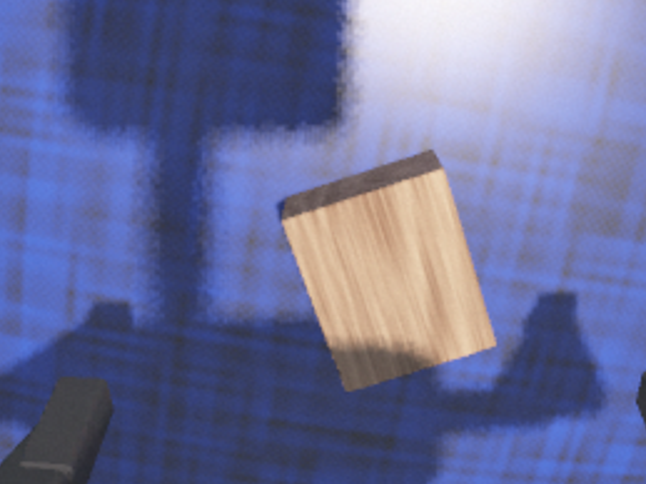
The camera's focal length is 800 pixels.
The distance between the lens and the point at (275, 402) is 0.198 m.
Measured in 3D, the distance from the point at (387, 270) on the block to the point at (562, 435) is 0.075 m.
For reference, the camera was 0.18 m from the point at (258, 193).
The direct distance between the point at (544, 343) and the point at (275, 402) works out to 0.068 m.
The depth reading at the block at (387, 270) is 0.164 m.
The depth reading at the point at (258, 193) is 0.18 m.
